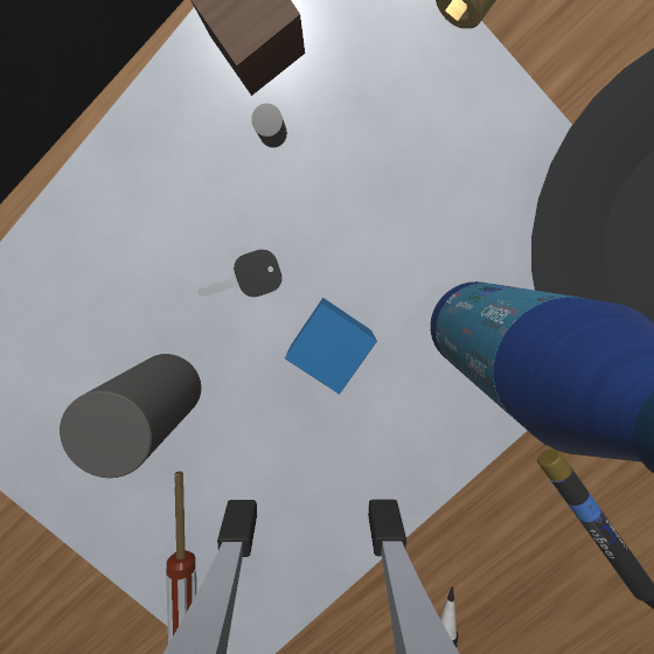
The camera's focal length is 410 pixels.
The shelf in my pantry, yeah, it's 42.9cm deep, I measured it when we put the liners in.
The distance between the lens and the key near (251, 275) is 26.2cm.
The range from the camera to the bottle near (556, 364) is 13.2cm.
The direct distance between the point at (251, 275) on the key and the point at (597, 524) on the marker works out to 28cm.
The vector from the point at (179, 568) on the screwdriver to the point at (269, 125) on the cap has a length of 28.6cm.
